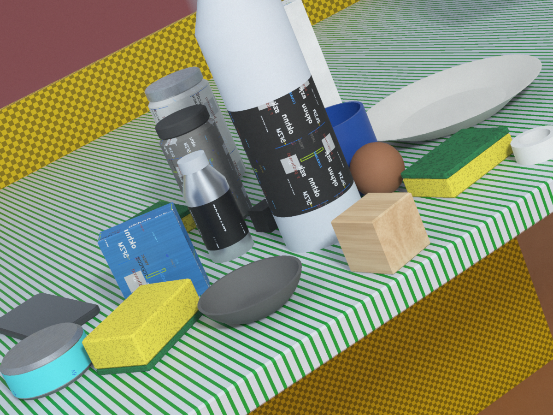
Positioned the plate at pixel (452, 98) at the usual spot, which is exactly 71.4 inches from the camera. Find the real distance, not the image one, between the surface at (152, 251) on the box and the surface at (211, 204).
4.7 inches
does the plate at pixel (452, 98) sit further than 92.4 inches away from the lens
nope
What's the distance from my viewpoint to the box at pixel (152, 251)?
57.4 inches
